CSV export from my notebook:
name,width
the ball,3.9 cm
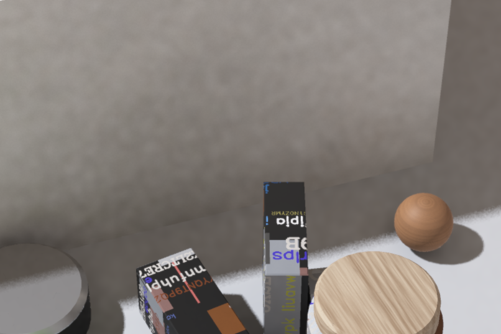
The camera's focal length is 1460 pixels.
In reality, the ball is 3.9 cm wide.
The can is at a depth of 92.5 cm.
